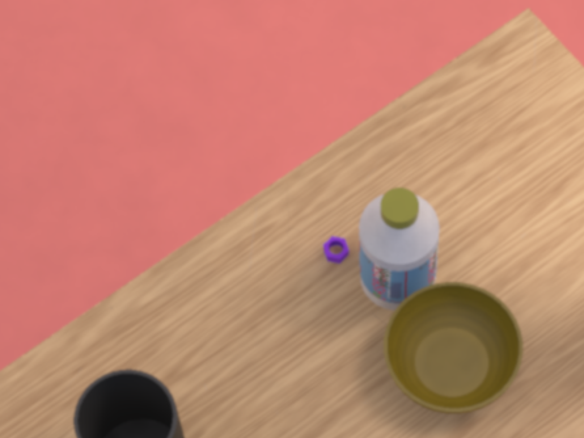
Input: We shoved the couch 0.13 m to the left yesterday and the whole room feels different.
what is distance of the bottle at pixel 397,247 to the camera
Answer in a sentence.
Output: Its depth is about 1.56 m.
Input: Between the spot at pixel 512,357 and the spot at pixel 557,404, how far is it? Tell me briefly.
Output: 0.05 m
